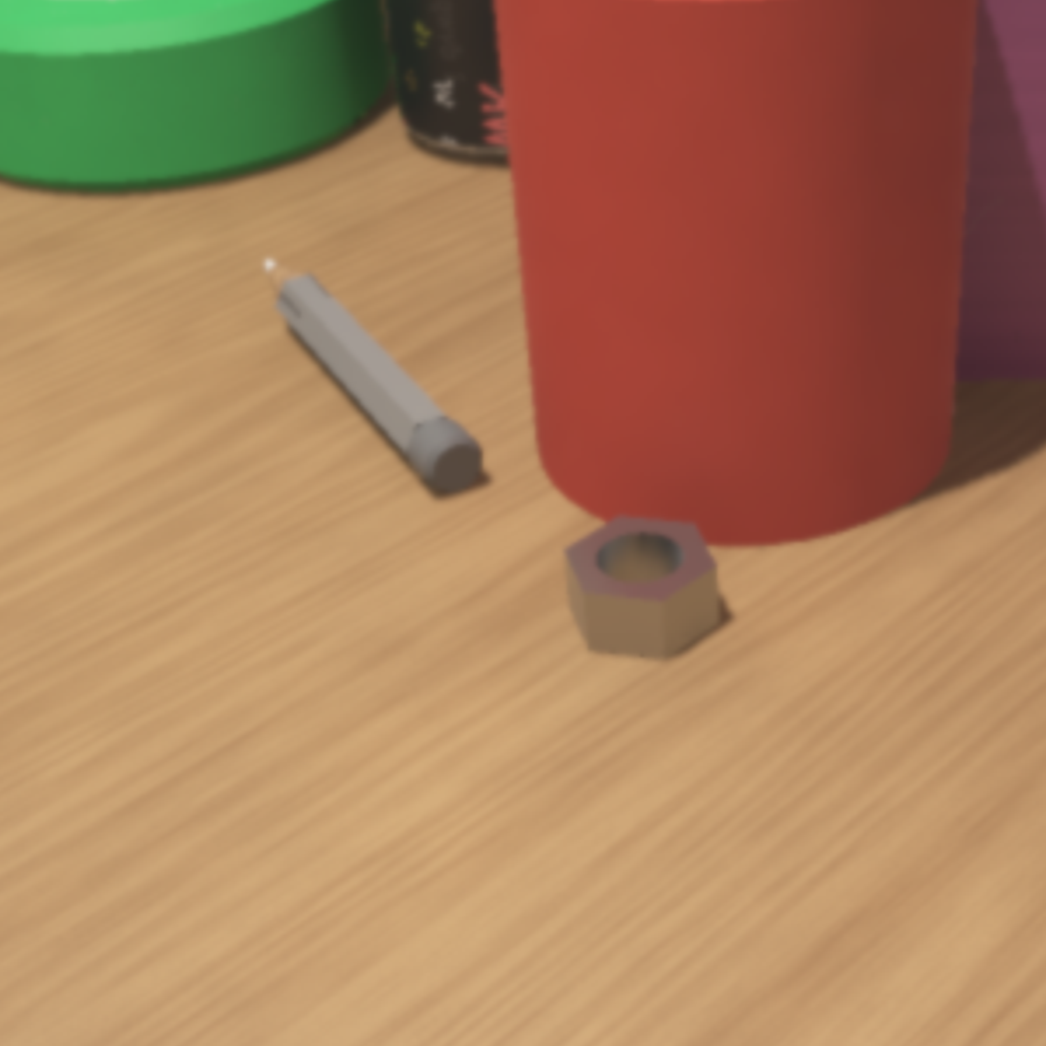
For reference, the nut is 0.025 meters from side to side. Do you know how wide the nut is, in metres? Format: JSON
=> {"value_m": 0.025}
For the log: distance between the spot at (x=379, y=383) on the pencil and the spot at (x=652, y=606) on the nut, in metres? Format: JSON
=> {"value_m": 0.094}
